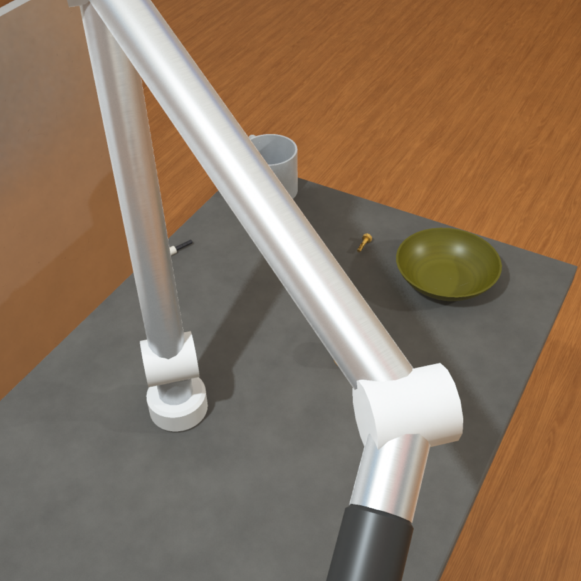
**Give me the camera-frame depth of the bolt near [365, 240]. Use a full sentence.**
The distance between the lens and the bolt near [365, 240] is 1169 millimetres.

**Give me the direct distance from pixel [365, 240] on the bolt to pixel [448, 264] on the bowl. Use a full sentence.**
The 3D distance between pixel [365, 240] on the bolt and pixel [448, 264] on the bowl comes to 126 millimetres.

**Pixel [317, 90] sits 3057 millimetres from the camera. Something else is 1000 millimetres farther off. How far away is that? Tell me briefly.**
Going by the figure you gave, it's 4057 millimetres.

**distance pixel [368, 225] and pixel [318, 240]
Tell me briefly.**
The distance from pixel [368, 225] to pixel [318, 240] is 663 millimetres.

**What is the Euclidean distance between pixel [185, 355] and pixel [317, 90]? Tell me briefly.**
Going straight from pixel [185, 355] to pixel [317, 90] covers 2356 millimetres.

